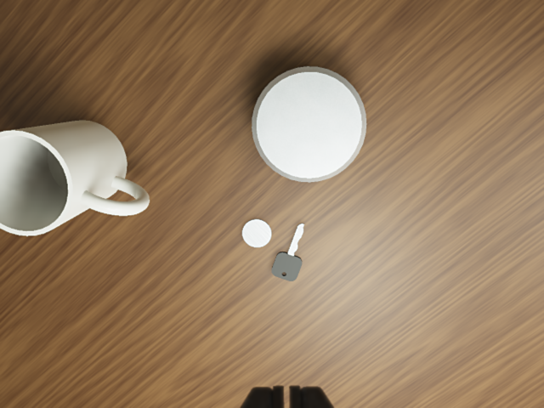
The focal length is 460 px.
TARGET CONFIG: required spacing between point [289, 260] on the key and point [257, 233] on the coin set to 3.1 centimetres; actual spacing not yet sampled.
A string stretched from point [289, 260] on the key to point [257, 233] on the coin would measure 3.7 centimetres.
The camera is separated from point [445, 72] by 35.7 centimetres.
